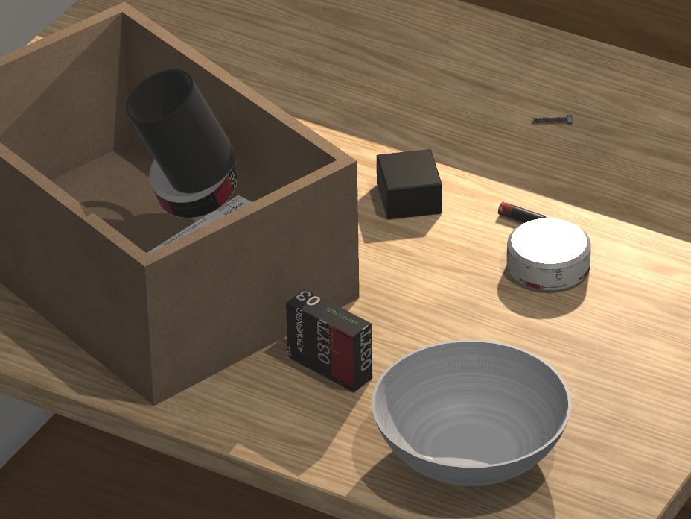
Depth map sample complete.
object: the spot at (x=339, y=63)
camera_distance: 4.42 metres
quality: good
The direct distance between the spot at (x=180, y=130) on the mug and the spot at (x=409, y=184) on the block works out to 0.36 metres.
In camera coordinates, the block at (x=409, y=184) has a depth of 4.12 metres.
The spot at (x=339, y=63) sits 4.42 metres from the camera.
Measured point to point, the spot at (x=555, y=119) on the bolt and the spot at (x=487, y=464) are 0.69 metres apart.
